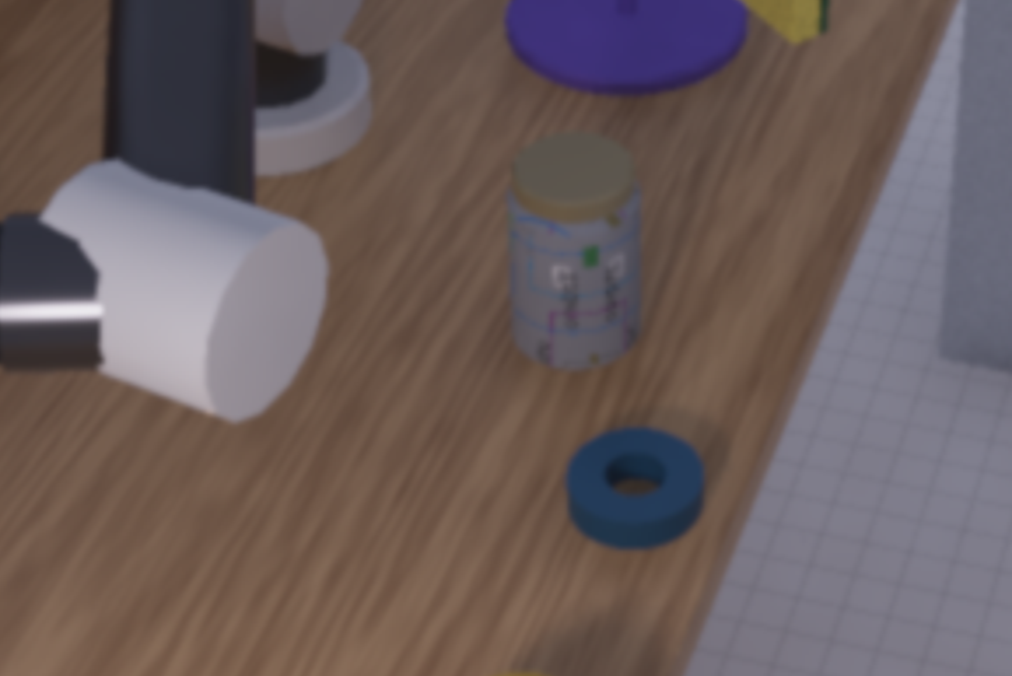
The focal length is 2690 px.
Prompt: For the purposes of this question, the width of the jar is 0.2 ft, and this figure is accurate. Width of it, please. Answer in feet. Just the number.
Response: 0.2

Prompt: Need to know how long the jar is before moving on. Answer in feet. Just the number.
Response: 0.4

